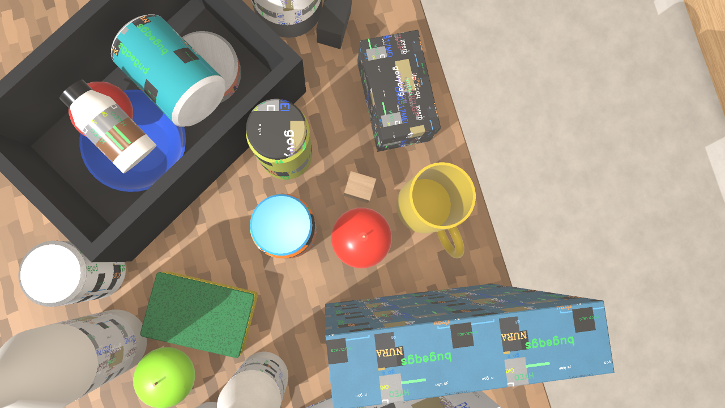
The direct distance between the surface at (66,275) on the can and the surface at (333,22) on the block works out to 16.1 inches.
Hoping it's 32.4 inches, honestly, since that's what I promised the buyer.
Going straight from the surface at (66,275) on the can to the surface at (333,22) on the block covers 16.1 inches.
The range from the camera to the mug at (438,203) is 28.3 inches.
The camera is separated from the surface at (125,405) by 26.6 inches.
